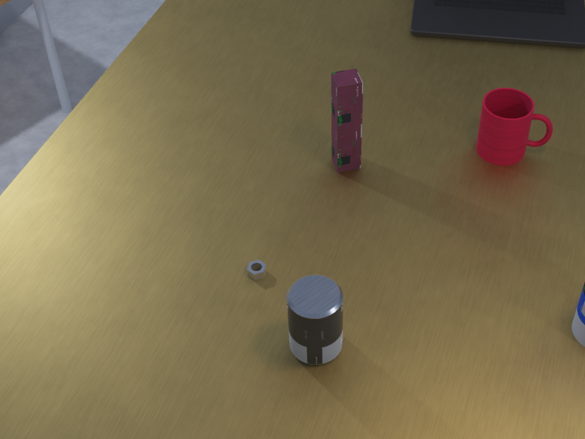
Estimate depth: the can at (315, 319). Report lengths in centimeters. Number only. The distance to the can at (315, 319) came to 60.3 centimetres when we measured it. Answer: 60.3
